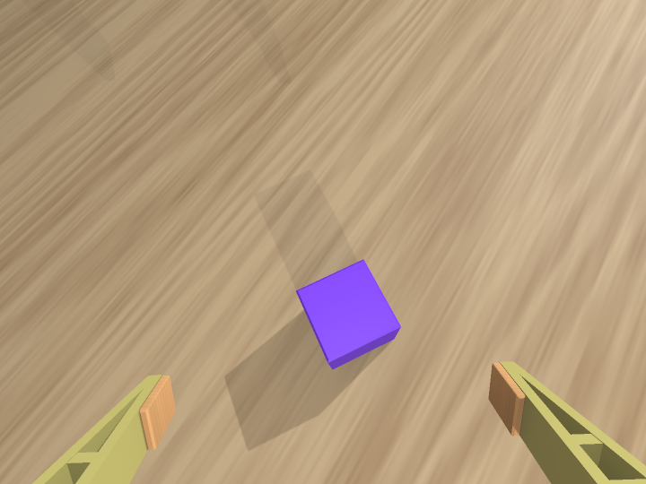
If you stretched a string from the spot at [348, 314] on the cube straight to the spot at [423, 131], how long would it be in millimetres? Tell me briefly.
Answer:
164 mm or so.
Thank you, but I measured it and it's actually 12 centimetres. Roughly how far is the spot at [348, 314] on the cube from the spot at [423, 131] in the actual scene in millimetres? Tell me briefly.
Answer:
It comes to 120 mm.
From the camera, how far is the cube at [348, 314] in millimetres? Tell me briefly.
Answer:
It's 134 mm away.
